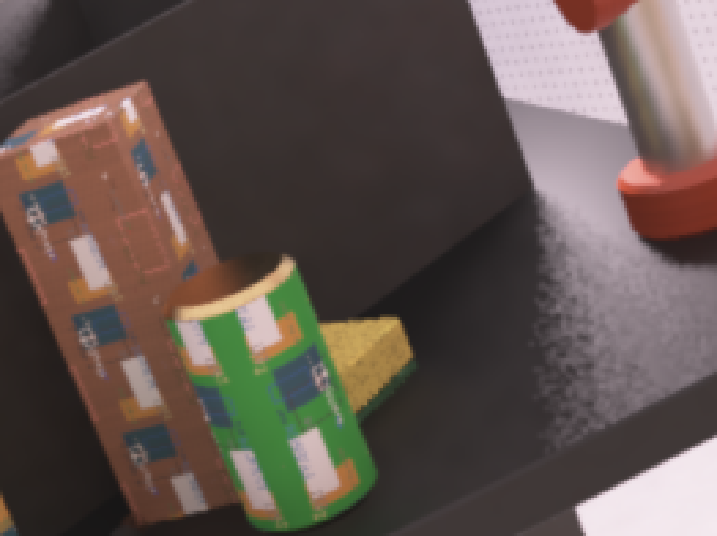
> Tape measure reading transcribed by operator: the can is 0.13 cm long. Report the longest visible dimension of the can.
Roughly 0.132 m. The 0.13 cm figure must have the wrong number or unit.
